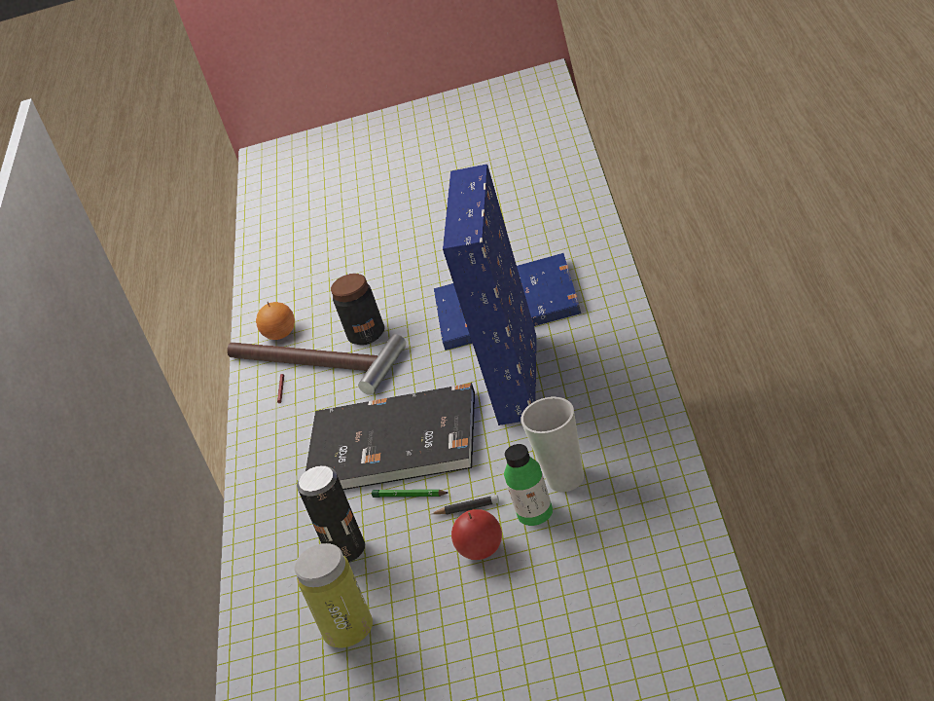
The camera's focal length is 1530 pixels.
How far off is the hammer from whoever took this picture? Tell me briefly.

2.33 m, roughly.

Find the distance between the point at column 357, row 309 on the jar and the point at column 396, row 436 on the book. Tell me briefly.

I'd say 0.26 m.

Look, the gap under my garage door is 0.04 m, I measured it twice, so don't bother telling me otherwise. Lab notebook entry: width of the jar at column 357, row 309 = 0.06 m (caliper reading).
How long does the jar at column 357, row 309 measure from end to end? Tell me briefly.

It's 0.11 m long.

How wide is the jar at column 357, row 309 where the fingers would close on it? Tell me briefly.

The stated value is 0.06 m.

